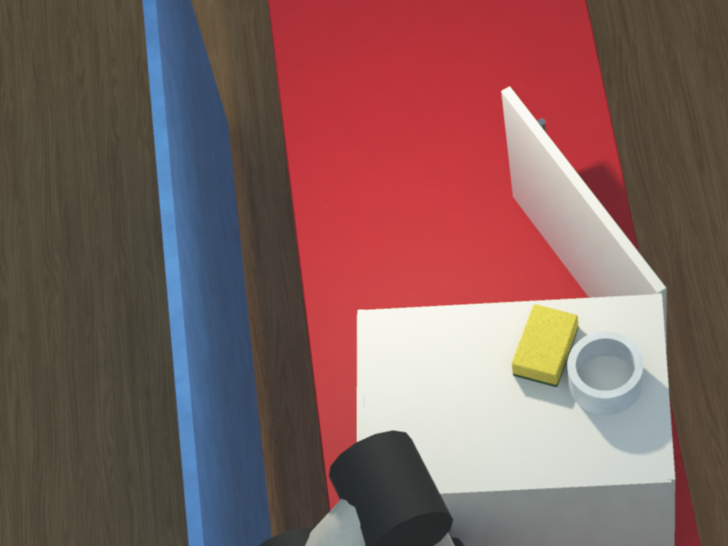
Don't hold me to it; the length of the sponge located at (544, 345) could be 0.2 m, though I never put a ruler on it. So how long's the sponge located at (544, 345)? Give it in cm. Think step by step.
Distance from the camera ≈ 289.5 cm
Edge pixels: (532, 380), (557, 310)
Size in pixels = √((557 − 532)² + (380 − 310)²) = 74 px
Focal length ≈ 2230 px
Physical size = distance from the camera × size in pixels / focal length = 289.5 × 74 / 2230 = 9.6 cm
